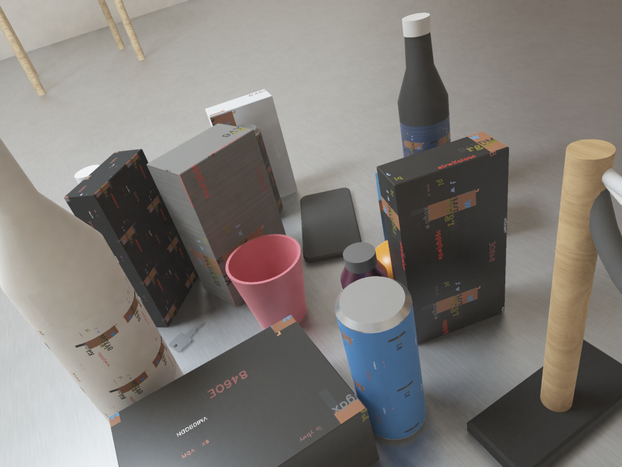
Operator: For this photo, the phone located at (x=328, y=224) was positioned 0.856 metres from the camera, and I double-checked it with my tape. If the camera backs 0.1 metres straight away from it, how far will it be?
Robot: 0.956 metres
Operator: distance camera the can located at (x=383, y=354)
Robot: 0.428 metres
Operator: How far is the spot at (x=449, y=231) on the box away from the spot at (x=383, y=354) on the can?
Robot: 0.171 metres
